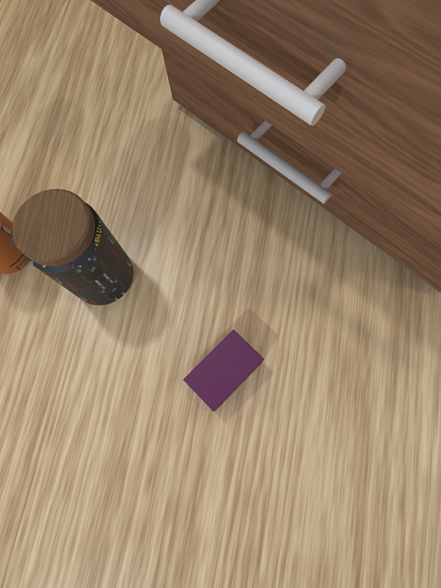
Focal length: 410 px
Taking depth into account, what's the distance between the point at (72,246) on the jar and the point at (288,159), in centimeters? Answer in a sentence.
I get 23.1 cm.

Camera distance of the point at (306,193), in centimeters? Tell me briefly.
Around 44.1 cm.

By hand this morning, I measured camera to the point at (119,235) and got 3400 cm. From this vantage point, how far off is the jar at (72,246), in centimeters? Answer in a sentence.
The jar at (72,246) sits about 31.2 cm away.

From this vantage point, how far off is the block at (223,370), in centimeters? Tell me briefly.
Around 38.1 cm.

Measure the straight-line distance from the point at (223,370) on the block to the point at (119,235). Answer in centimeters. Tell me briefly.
~19.4 cm

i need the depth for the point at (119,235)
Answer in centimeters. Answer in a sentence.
3400 cm can't be right. It looks like about 45.7 cm.

